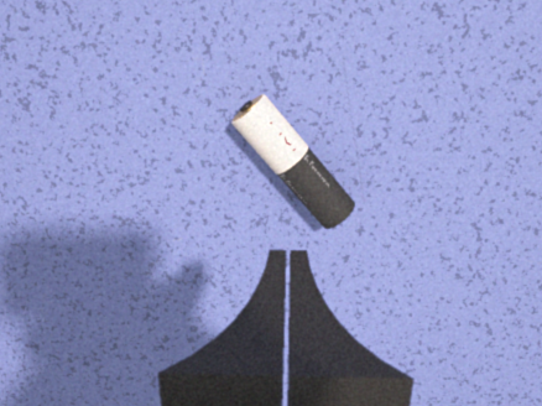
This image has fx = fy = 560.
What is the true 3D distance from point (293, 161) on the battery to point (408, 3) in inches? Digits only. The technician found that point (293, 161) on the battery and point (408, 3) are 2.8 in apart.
2.8
